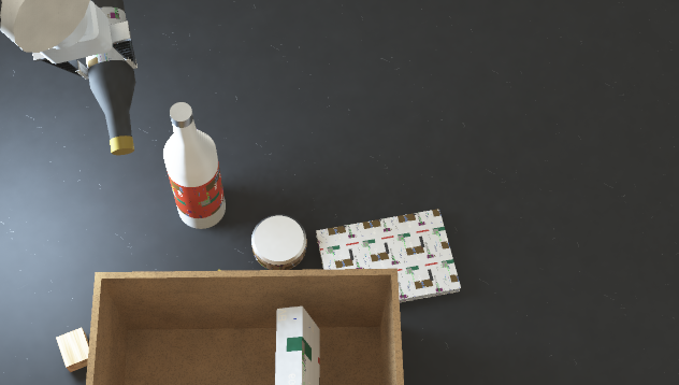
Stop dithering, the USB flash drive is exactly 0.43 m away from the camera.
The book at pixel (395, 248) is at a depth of 1.57 m.
